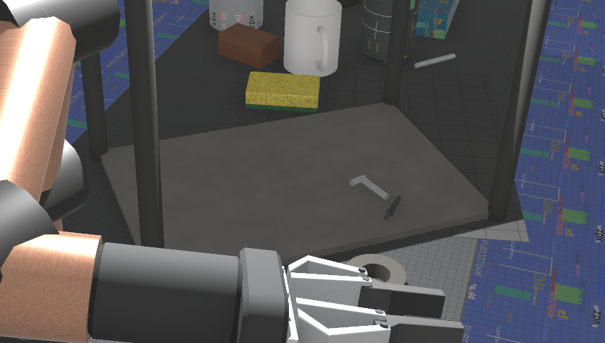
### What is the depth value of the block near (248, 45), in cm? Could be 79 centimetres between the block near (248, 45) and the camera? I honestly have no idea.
130 centimetres

